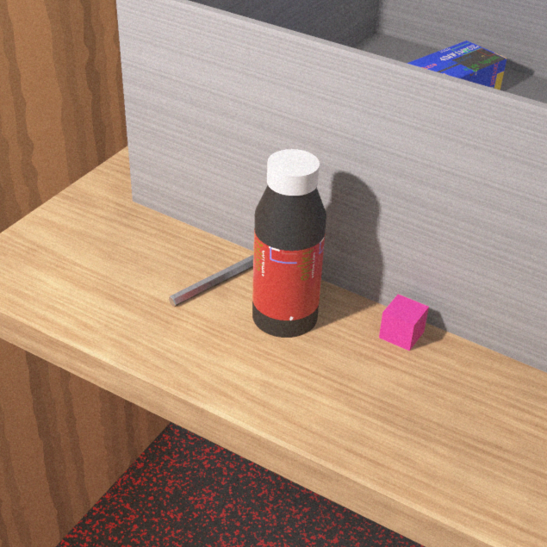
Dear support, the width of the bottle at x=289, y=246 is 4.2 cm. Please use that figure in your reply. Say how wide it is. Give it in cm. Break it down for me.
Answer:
Real size = 4.2 cm (as stated)
Answer: 4.2 cm
